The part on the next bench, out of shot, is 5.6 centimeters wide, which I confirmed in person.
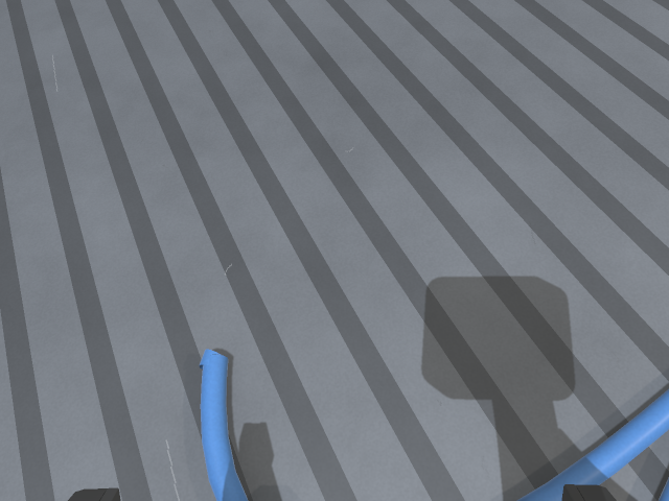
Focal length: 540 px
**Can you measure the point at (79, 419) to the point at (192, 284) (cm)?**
4.9

